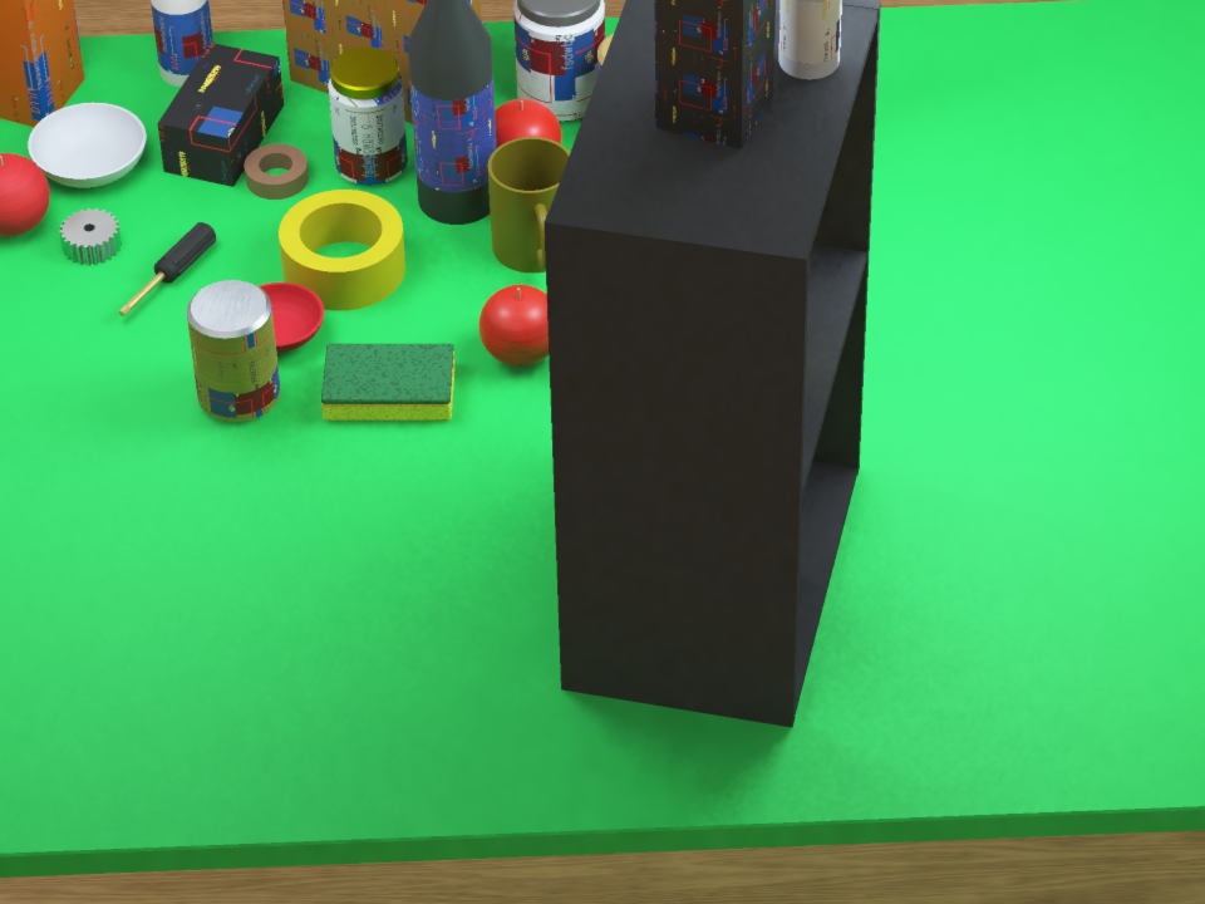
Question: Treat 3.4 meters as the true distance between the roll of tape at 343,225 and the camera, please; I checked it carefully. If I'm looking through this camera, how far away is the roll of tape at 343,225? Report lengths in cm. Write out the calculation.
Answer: Depth = 340.0 cm (your figure)
There's nothing to calculate: the depth is 340.0 cm.
